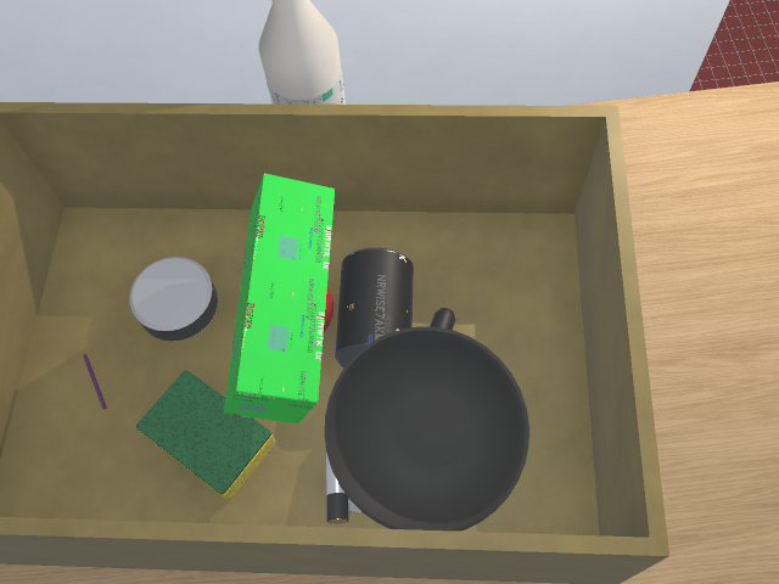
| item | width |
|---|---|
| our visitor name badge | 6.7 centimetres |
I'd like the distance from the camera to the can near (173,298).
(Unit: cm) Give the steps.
Real size ≈ 8.2 cm
Edge pixels: (136, 317), (210, 280)
Size in the image = √((210 - 136)² + (317 - 280)²) = 83 px
Focal length ≈ 800 px
Depth = focal length · real size / size in the image = 800 · 8.2 / 83 = 79.0 cm
